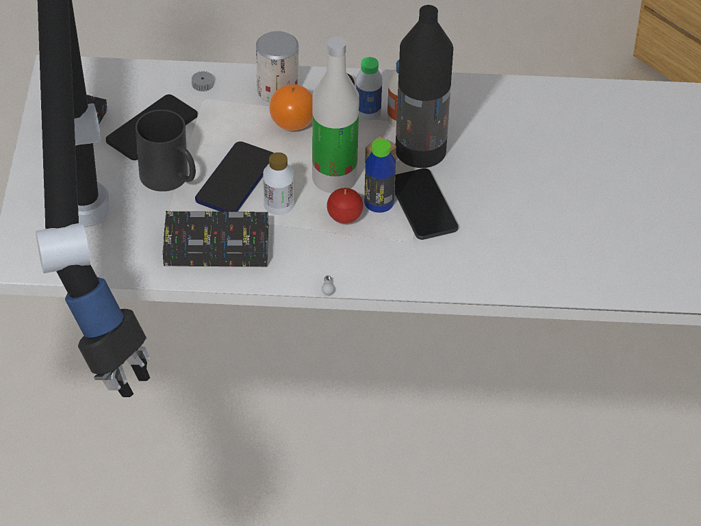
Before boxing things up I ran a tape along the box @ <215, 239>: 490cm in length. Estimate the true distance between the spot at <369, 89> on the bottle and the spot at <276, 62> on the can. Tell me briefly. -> They're about 17cm apart.
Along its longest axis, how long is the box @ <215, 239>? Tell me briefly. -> That 490cm doesn't fit this picture. I'd estimate 17cm.
